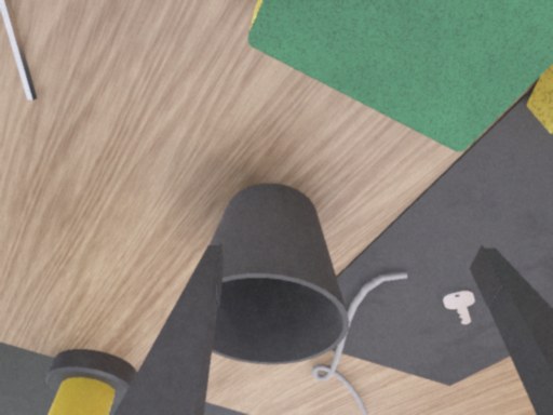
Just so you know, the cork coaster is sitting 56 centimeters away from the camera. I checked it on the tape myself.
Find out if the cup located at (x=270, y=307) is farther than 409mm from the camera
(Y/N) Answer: N
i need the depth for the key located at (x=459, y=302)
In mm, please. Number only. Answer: 318
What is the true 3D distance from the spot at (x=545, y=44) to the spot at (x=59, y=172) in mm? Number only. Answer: 261
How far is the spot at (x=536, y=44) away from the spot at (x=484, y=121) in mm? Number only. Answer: 34
